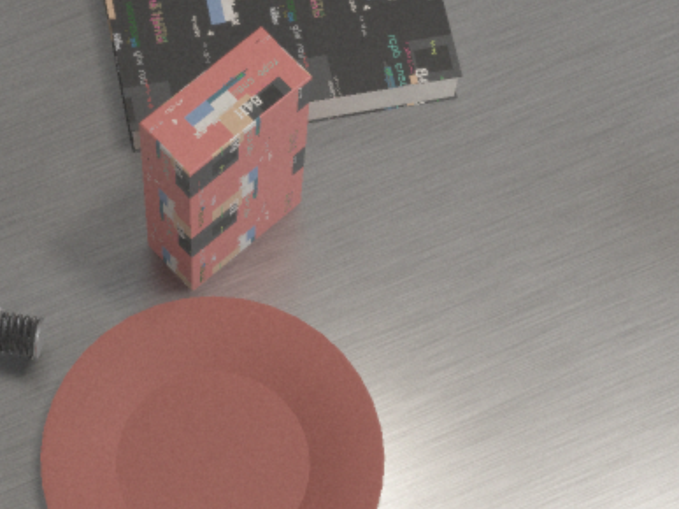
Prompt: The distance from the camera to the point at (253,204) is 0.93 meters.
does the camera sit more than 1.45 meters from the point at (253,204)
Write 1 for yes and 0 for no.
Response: 0

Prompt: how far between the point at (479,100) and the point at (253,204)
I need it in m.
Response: 0.14 meters

